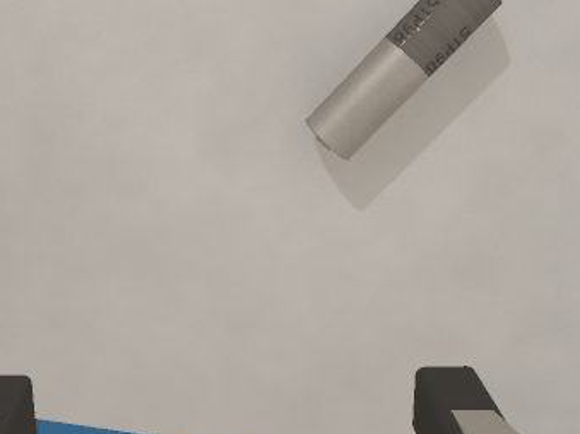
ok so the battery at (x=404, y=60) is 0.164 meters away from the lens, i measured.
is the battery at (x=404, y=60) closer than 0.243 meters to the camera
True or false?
true

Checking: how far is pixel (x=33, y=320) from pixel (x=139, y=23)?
0.084 meters

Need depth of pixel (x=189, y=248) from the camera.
0.19 meters

